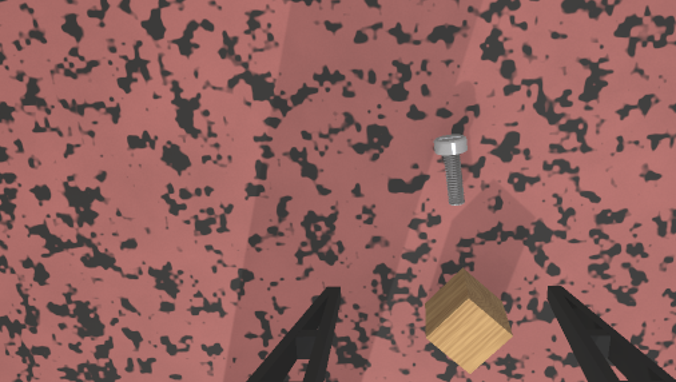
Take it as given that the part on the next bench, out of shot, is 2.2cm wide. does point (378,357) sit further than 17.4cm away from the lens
yes
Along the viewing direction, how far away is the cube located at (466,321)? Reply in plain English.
Along the camera's viewing axis, the cube located at (466,321) is 21cm out.
